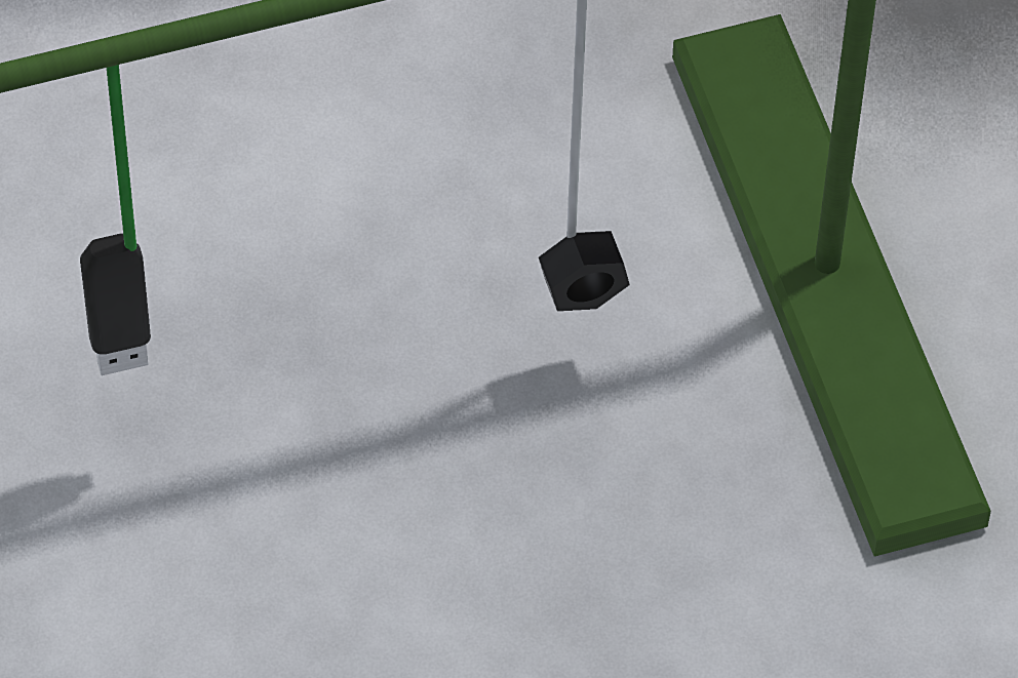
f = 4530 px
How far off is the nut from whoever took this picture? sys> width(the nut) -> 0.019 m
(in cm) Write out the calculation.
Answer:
Real size = 1.9 cm (as stated)
Opposite edges: (547, 285), (621, 257)
Size in pixels = √((621 - 547)² + (285 - 257)²) = 79 px
Distance = focal length × real size / size in pixels = 4530 × 1.9 / 79 = 108.9 cm
